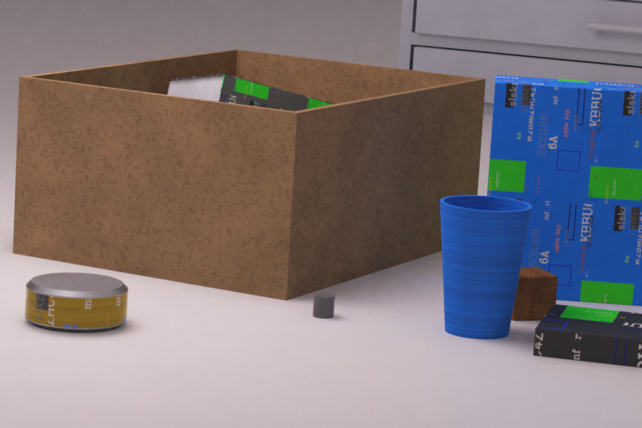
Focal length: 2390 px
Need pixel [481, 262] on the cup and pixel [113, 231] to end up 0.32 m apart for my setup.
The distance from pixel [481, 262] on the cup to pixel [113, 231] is 0.39 m.
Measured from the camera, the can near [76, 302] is 1.96 m away.
